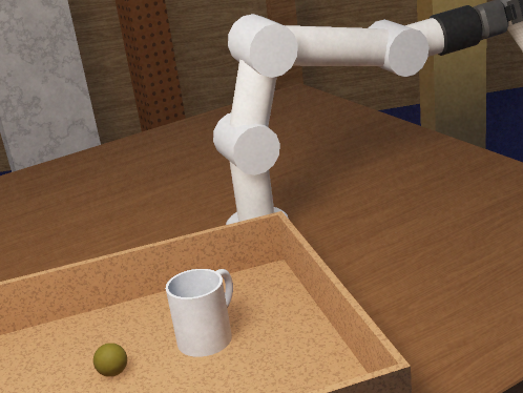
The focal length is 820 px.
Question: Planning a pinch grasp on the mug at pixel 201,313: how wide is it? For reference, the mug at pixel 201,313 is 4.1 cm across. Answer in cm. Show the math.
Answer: Actual span ≈ 4.1 cm (as stated)
So the width is 4.1 cm.
